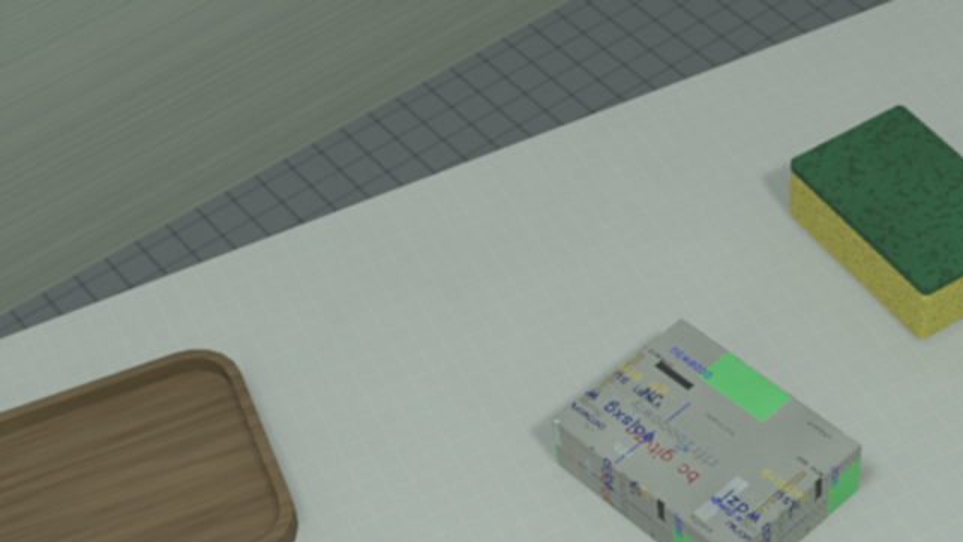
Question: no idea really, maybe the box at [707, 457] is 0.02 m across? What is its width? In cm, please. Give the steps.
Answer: Depth: about 72.7 cm
Edge pixels: (609, 376), (807, 532)
Span in pixels = sqrt((807 - 609)^2 + (532 - 376)^2) = 252 px
Focal length: about 1980 px
Real span = depth * span in pixels / focal length = 72.7 * 252 / 1980 = 9.3 cm
